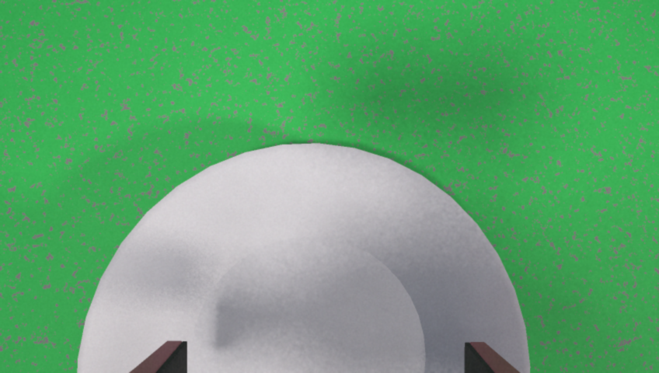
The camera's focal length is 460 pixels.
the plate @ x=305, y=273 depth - 19.8 cm.
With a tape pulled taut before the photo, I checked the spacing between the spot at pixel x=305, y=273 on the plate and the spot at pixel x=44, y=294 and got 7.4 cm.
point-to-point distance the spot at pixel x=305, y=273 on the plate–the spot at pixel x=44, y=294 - 7.4 cm.
